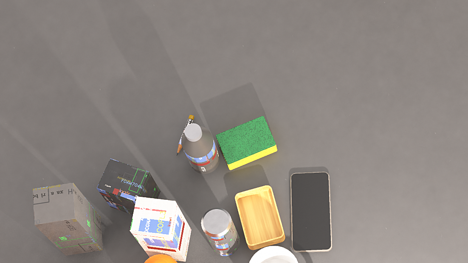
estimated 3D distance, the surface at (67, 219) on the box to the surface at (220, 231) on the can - 26 cm
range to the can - 185 cm
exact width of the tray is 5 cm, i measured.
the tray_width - 5 cm
